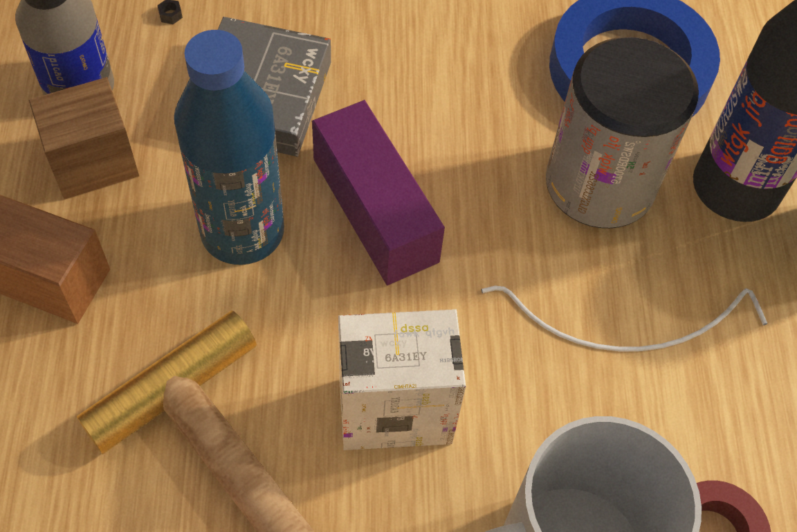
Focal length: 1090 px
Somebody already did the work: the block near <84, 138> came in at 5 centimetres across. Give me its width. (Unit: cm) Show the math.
Physical size = 5.0 cm (from the question)
There's nothing to calculate: the width is 5.0 cm.
